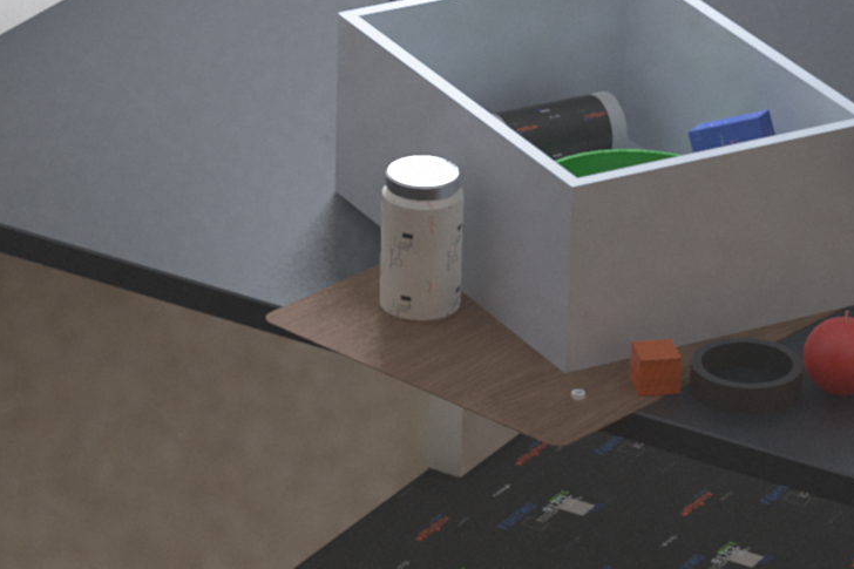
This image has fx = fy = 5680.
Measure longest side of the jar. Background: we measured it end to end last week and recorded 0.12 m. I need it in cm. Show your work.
Physical span = 12.0 cm (given)
No estimate is needed, so the answer is 12.0 cm.
